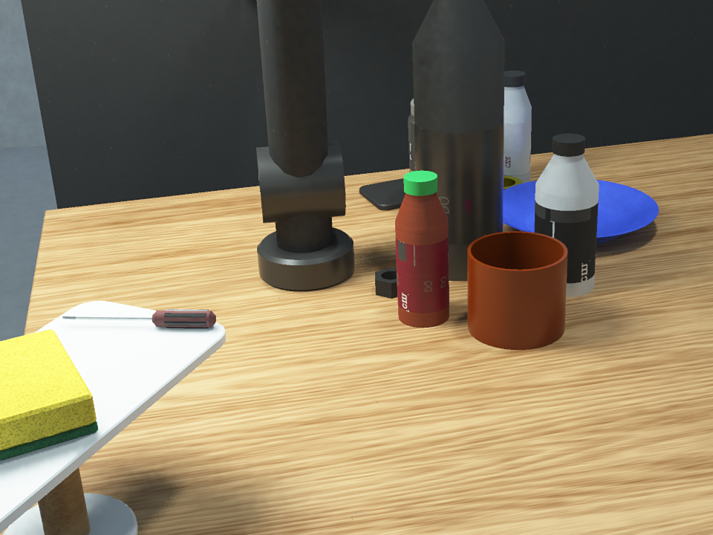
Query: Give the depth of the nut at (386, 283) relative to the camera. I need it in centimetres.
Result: 103.4 centimetres
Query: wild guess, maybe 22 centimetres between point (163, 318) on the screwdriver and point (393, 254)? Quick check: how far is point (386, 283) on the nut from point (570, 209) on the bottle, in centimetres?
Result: 18.9 centimetres
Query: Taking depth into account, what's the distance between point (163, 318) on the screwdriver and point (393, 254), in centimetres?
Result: 43.2 centimetres
